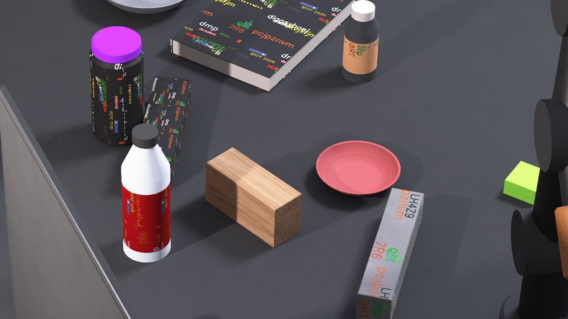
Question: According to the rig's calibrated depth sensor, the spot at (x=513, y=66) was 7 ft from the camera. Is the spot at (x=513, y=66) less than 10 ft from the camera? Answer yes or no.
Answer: yes

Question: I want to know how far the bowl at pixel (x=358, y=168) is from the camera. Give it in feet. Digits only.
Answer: 7

